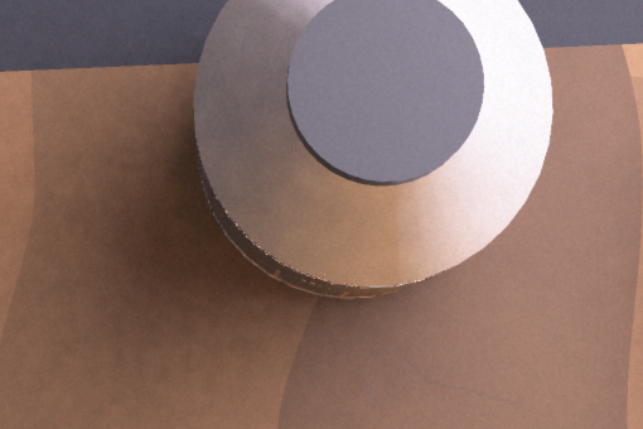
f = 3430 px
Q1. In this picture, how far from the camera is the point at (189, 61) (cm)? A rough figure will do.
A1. 67 centimeters

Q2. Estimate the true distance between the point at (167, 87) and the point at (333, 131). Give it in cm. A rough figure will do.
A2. 15 centimeters

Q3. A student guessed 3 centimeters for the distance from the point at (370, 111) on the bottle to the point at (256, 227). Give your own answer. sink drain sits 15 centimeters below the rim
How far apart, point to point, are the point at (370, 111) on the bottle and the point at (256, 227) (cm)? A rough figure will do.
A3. 5 centimeters

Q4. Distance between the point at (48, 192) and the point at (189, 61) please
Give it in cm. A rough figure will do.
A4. 4 centimeters

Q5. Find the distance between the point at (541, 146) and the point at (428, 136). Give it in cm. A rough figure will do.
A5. 5 centimeters

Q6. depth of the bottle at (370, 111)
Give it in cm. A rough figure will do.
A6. 52 centimeters

